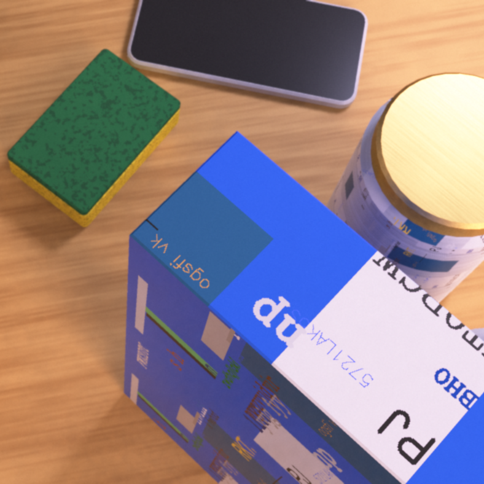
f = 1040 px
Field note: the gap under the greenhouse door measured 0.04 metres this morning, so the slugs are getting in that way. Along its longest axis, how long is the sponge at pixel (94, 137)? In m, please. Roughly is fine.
The overall length of the sponge at pixel (94, 137) works out to 0.1 metres.
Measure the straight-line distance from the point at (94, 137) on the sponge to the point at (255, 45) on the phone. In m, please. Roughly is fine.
Straight-line distance, the point at (94, 137) on the sponge to the point at (255, 45) on the phone: 0.13 metres.
